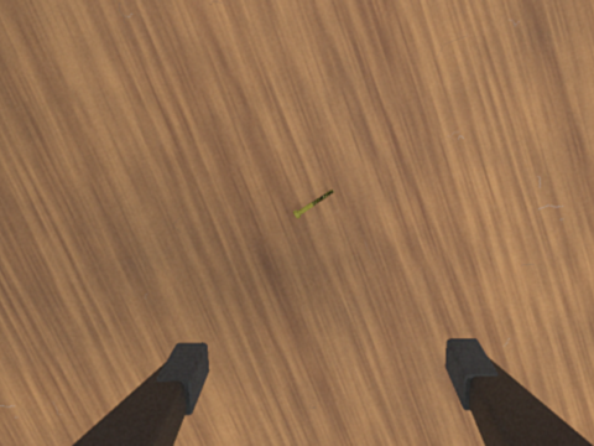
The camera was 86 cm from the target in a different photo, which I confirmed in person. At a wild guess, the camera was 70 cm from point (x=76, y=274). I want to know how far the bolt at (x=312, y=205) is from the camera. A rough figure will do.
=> Around 33 cm
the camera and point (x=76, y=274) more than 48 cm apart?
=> No
